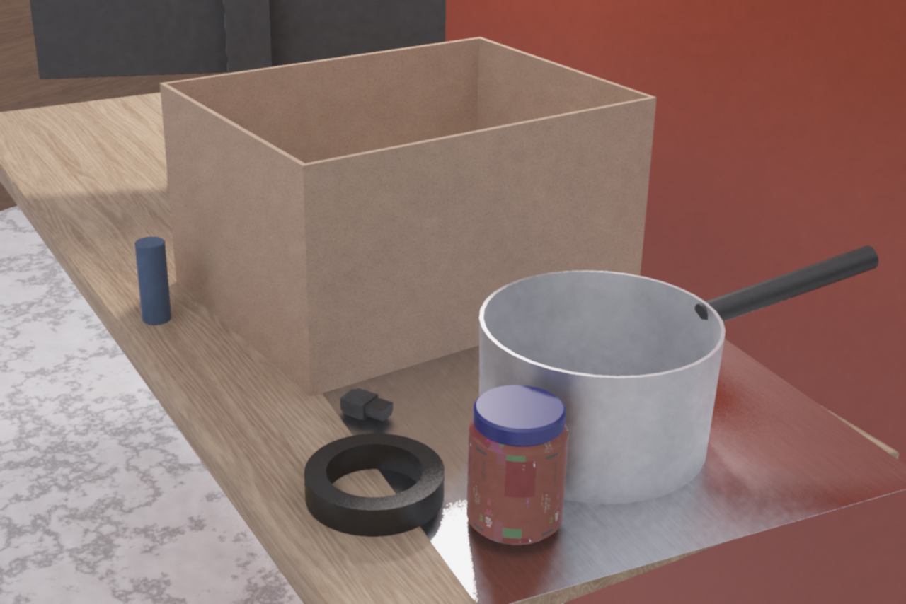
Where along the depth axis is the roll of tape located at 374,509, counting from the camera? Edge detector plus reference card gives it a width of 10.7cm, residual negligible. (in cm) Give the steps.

Real size = 10.7 cm (given)
Edge pixels: (304, 485), (444, 485)
Apparent size = 444 - 304 = 140 px
Focal length ~ 1240 px
Distance = focal length * real size / apparent size = 1240 * 10.7 / 140 = 94.8 cm
